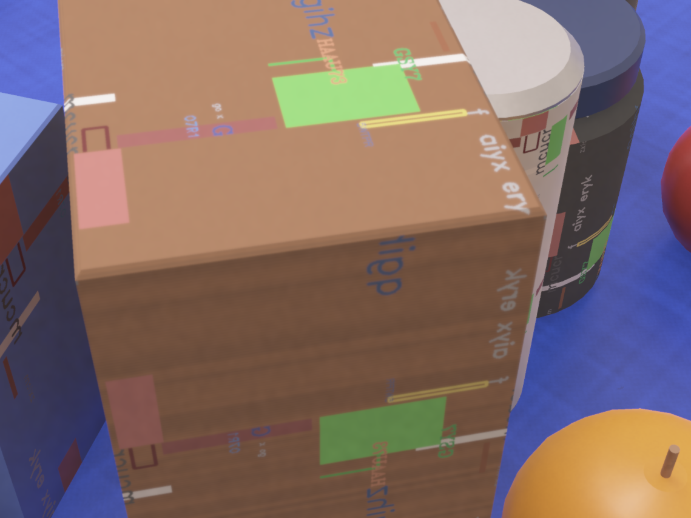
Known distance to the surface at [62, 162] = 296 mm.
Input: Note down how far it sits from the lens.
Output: 296 mm
